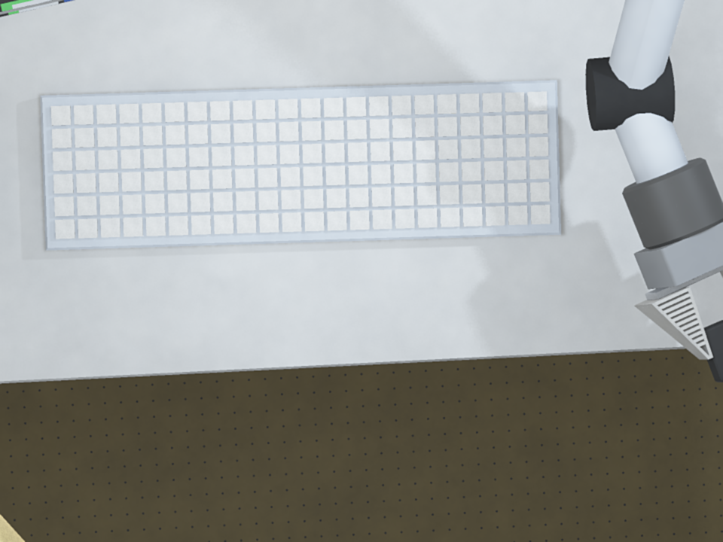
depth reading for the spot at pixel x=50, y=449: 2.47 m.
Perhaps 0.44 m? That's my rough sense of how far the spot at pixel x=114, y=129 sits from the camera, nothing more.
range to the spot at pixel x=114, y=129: 1.64 m.
